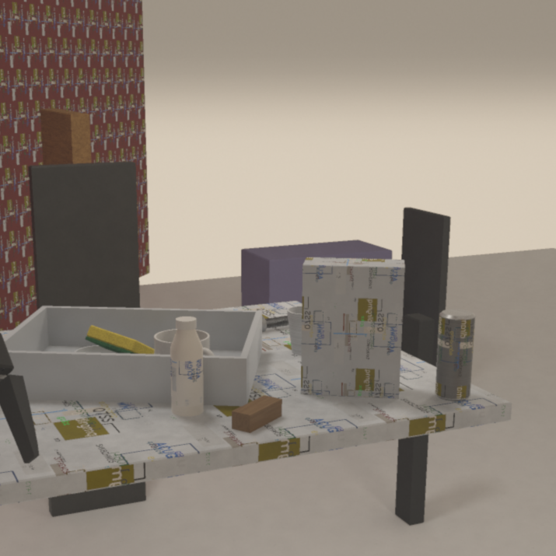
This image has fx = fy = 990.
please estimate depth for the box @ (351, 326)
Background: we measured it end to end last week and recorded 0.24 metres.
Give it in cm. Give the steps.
Physical span ≈ 24.0 cm (as stated)
Edges: (350, 395), (353, 258)
Apparent span = √((353 - 350)² + (395 - 258)²) = 137 px
Depth = focal length × physical span / apparent span = 990 × 24.0 / 137 = 173.4 cm
